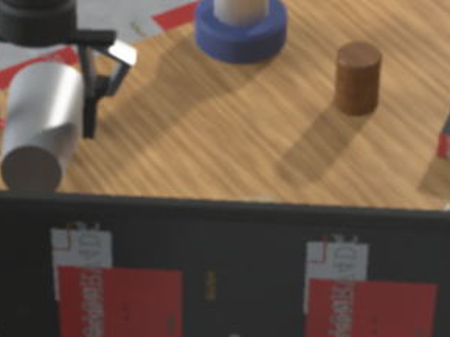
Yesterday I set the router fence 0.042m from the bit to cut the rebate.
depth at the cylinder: 1.71m.
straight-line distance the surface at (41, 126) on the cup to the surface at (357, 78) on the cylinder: 0.41m.
